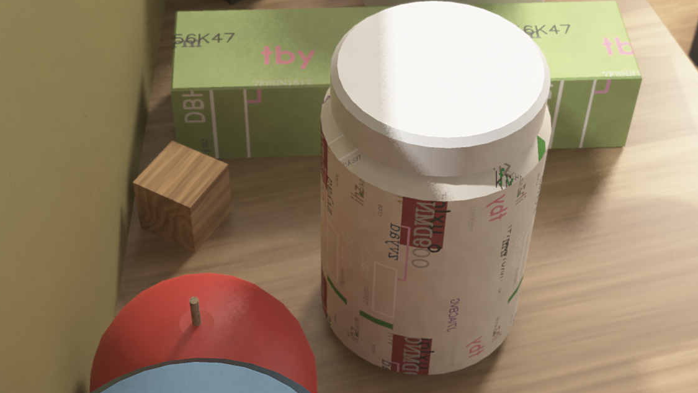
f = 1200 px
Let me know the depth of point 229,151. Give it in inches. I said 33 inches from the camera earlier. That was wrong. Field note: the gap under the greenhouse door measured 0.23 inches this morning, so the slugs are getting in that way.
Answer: The camera is 18.3 inches from point 229,151.
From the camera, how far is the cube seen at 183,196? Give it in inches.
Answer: Close to 16.6 inches.
